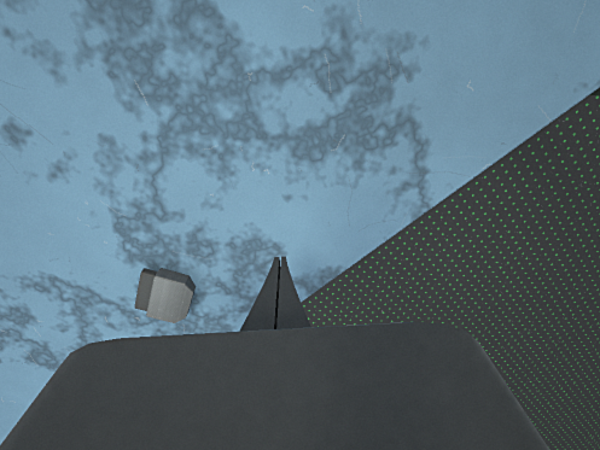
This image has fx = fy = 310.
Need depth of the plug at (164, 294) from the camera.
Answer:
approx. 19.6 centimeters
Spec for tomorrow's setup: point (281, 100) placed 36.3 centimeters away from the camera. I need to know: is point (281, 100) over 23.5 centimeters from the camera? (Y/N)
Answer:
N
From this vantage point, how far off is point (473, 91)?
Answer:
approx. 15.7 centimeters
